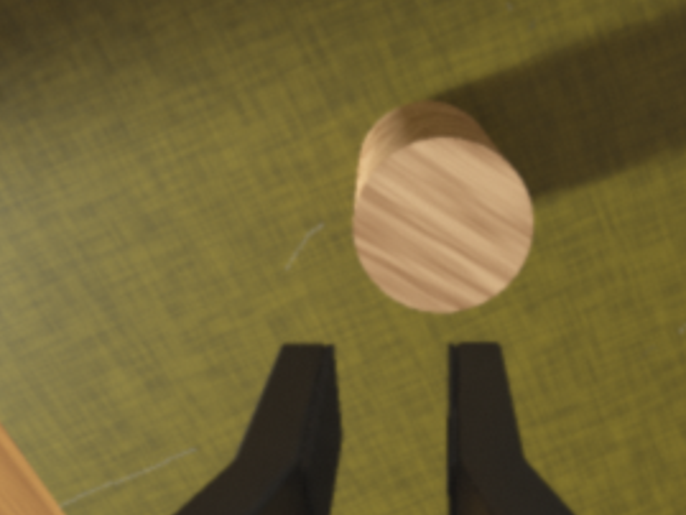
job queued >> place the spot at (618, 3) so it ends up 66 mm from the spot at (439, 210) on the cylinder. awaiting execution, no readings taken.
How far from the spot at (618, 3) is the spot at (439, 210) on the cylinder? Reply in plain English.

About 90 mm.

